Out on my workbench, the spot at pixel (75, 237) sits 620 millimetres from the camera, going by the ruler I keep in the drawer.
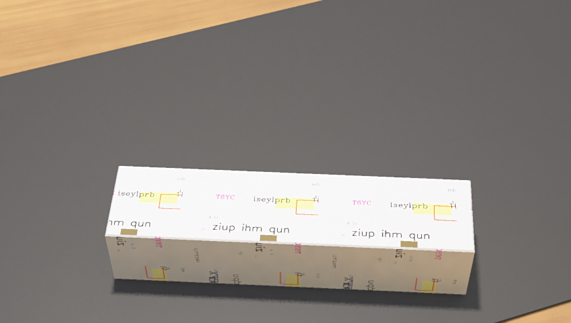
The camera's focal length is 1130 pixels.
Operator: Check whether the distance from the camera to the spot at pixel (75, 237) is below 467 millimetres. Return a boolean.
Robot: false
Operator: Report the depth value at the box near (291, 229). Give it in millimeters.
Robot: 573
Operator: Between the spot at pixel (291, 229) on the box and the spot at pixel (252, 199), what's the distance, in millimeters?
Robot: 28
